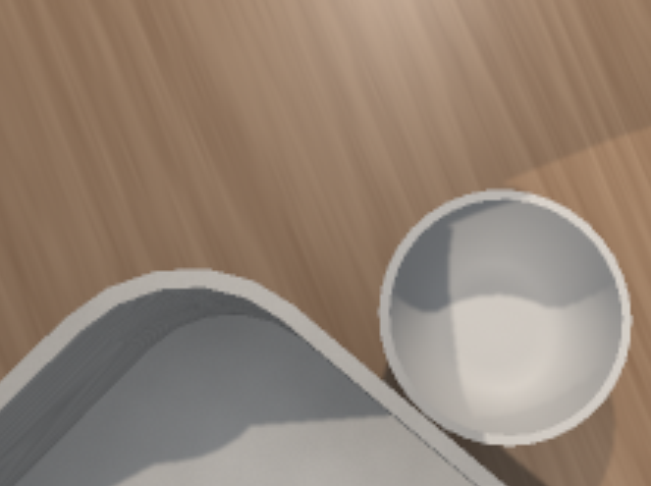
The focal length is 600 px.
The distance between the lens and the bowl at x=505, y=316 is 19.5 centimeters.
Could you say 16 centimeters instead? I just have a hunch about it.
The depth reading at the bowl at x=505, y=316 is 19.5 centimeters.
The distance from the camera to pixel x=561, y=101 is 21.9 centimeters.
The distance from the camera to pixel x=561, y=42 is 22.5 centimeters.
